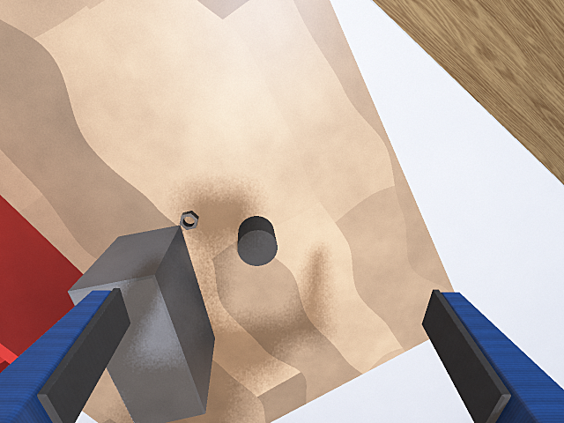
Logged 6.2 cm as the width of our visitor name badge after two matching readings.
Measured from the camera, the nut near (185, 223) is 23.8 cm away.
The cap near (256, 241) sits 22.2 cm from the camera.
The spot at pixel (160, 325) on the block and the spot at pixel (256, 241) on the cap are 8.3 cm apart.
